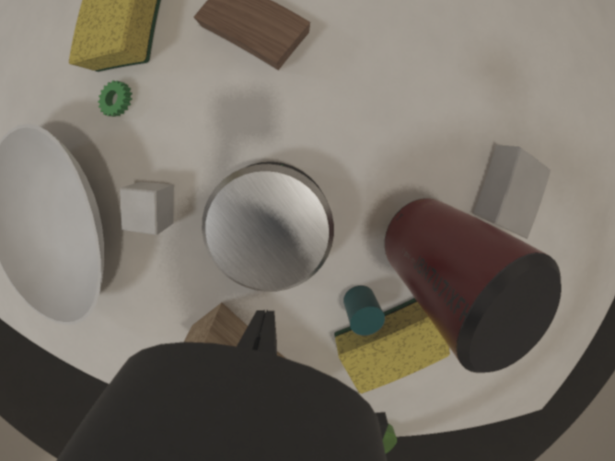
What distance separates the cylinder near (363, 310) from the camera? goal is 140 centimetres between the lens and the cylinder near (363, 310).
19 centimetres or so.

